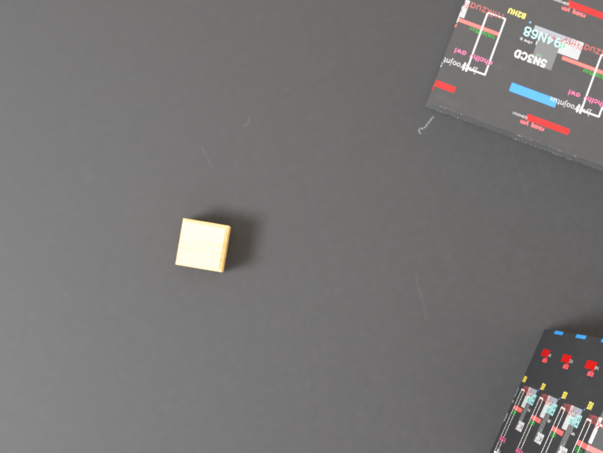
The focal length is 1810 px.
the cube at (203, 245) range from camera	78.1cm.
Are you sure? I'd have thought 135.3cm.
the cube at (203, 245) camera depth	78.1cm.
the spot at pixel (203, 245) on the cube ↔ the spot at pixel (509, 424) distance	15.3cm.
